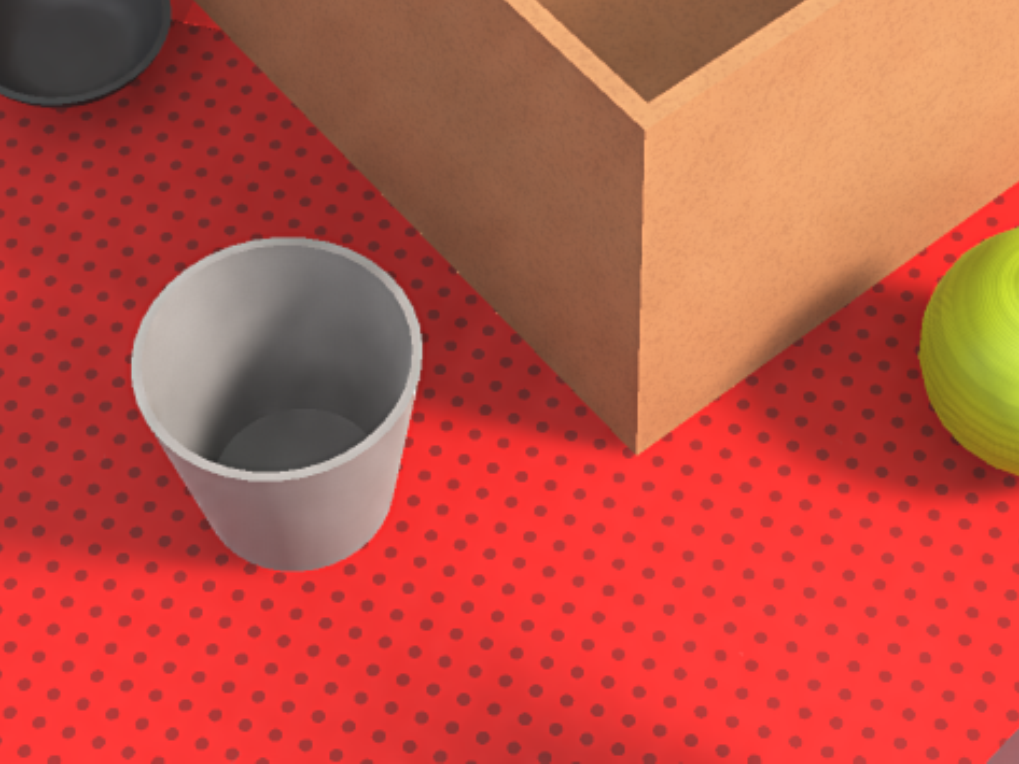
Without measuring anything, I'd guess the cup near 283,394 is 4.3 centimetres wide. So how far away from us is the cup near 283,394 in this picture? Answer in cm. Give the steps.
Physical size ~ 8.4 cm
Edge pixels: (178, 468), (417, 319)
Size in the image = sqrt((417 - 178)**2 + (468 - 319)**2) = 282 px
Focal length ~ 2650 px
Distance = focal length * physical size / size in the image = 2650 * 8.4 / 282 = 78.9 cm
